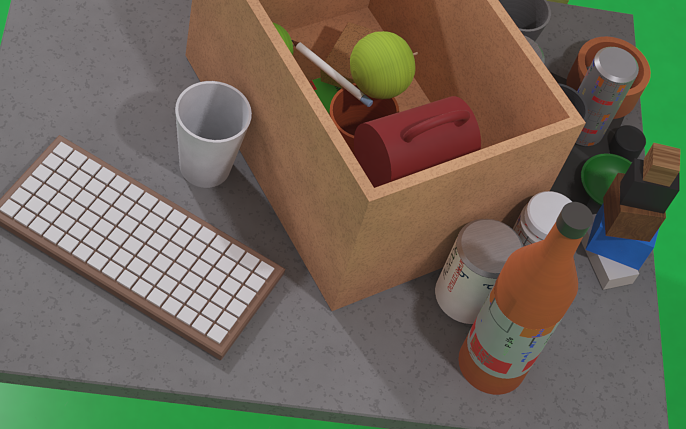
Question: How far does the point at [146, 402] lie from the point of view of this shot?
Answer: Approx. 2.41 m

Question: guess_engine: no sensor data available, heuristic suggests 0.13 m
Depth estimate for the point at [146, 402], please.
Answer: Approx. 2.41 m

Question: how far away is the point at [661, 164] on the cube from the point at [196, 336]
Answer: Approx. 0.52 m

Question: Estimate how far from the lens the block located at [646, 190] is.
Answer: Approx. 1.49 m

